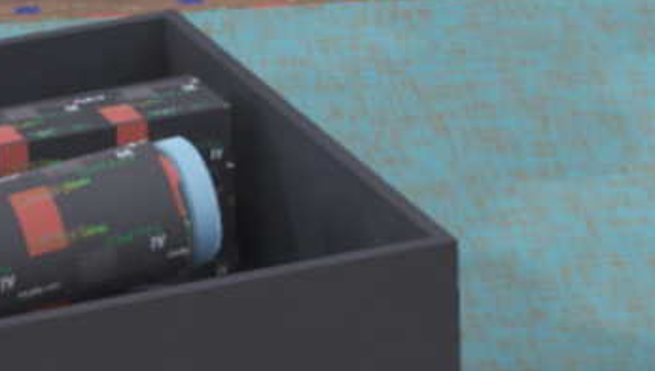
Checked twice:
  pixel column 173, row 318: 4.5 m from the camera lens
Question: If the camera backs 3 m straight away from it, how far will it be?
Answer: 7.5 m

